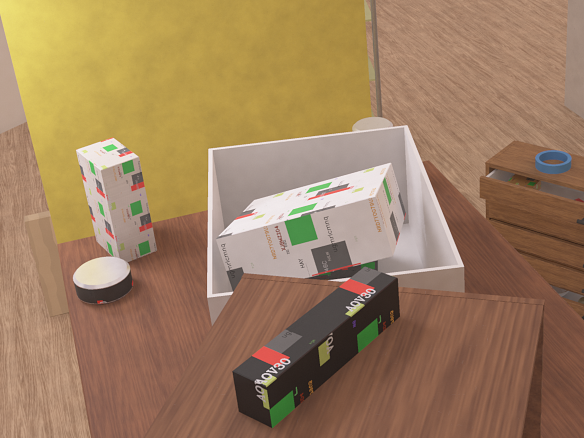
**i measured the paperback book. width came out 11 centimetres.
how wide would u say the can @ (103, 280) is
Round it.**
8 centimetres

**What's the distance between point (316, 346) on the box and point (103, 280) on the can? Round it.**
69 centimetres

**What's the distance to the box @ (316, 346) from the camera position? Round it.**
86 centimetres

